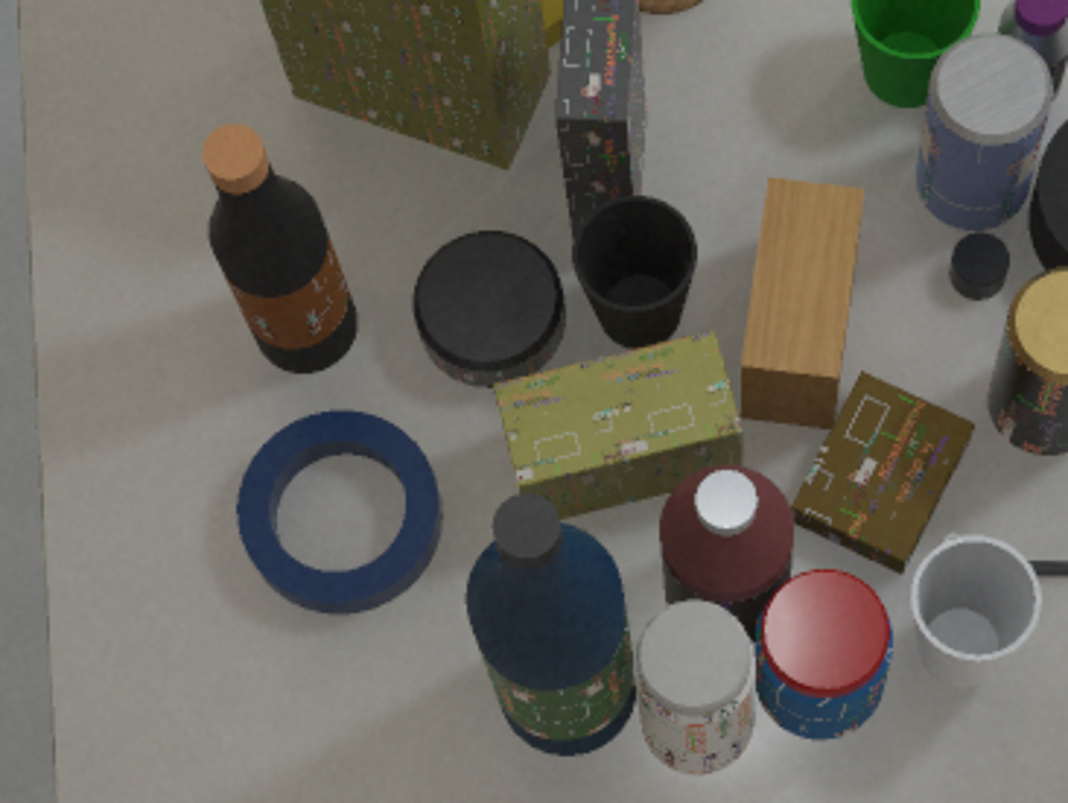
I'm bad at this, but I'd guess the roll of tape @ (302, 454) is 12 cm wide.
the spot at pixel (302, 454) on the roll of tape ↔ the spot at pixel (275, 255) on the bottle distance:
15 cm
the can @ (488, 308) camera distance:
147 cm
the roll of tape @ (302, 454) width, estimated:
11 cm
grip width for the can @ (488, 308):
8 cm
